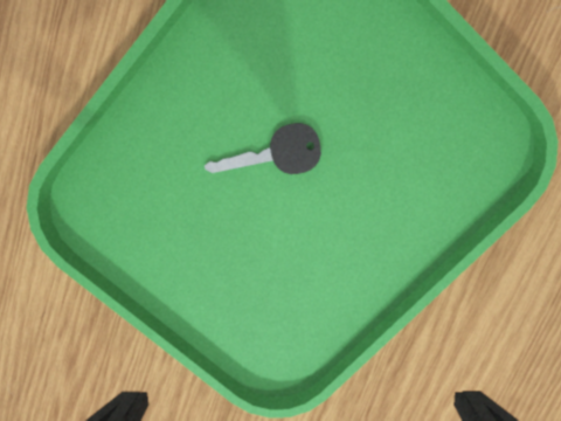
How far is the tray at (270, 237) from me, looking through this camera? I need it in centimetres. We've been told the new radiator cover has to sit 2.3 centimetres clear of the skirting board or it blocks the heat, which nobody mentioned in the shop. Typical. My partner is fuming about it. 22.9 centimeters.
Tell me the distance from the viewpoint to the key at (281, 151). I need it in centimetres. 21.5 centimeters.
